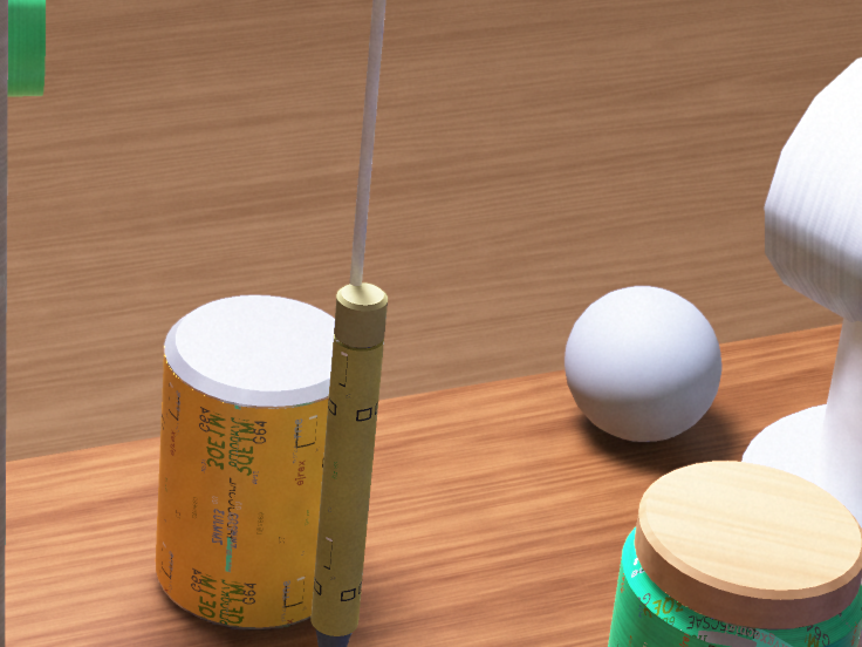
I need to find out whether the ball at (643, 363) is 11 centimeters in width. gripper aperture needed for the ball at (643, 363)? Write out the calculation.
Depth ~ 100.8 cm
Endpoints: (572, 328), (714, 399)
Size in pixels = sqrt((714 - 572)**2 + (399 - 328)**2) = 159 px
Focal length ~ 2370 px
Physical size = depth * size in pixels / focal length = 100.8 * 159 / 2370 = 6.8 cm
